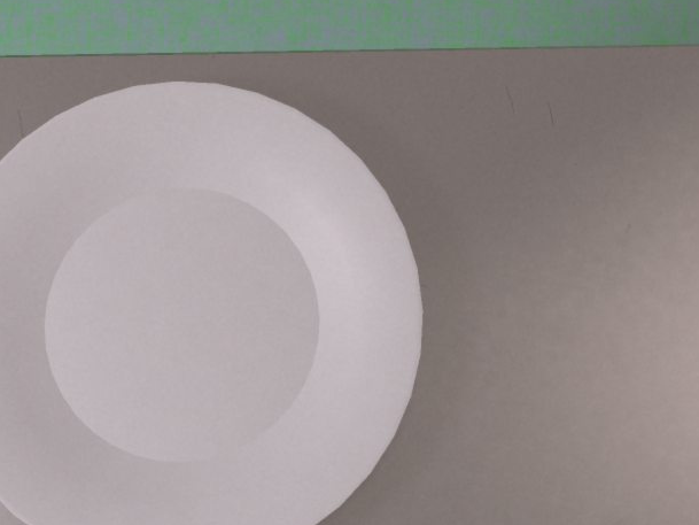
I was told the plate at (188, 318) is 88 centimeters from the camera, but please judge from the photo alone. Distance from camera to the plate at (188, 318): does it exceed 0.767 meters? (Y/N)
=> N
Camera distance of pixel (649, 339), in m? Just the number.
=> 0.633
